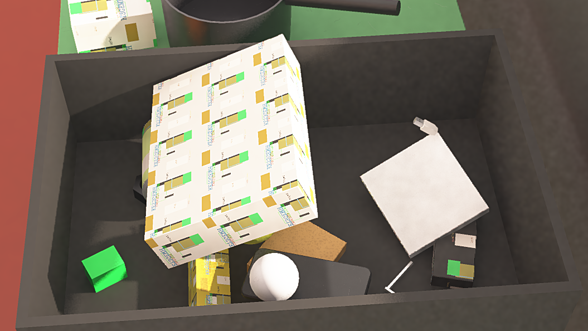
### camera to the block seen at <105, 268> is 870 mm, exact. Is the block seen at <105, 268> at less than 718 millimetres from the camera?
No

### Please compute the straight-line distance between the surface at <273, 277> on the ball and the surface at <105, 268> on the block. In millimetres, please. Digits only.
182

